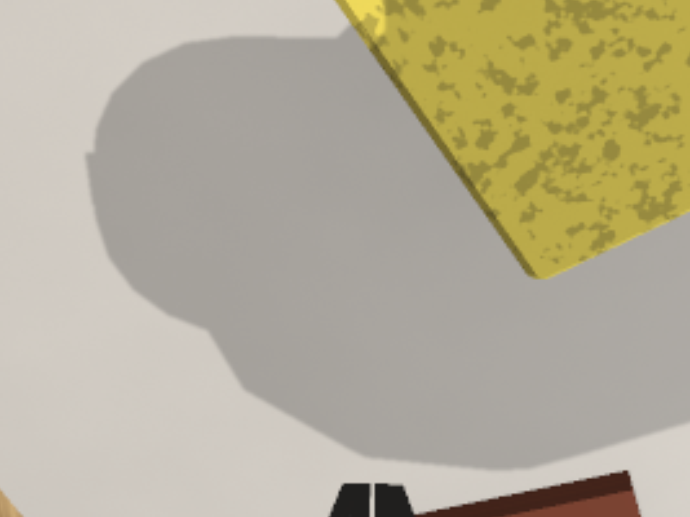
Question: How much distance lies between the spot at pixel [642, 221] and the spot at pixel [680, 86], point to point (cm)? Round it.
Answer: 3 cm.

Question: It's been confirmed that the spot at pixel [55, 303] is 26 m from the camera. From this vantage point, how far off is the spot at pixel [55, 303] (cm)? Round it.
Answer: Roughly 26 cm. The 26 m figure must have the wrong number or unit.

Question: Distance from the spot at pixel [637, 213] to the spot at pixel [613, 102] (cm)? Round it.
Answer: 2 cm.

